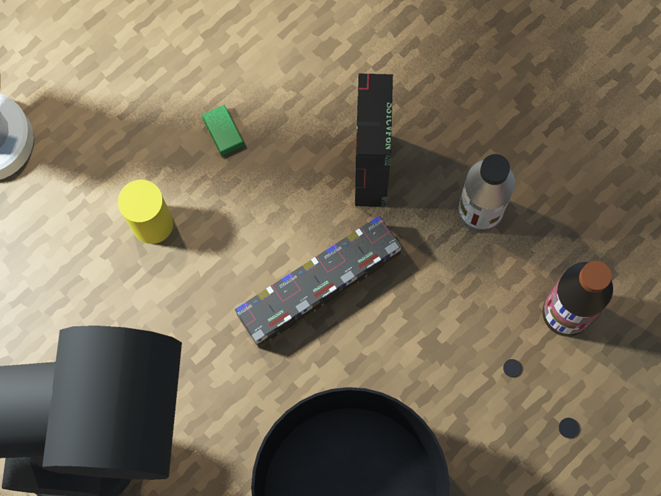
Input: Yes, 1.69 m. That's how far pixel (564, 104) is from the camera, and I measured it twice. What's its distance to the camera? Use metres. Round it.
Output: 1.69 m
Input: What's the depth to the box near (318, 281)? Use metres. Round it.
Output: 1.58 m
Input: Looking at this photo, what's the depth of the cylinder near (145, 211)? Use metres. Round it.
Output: 1.55 m
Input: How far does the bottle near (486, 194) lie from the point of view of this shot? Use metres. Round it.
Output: 1.51 m
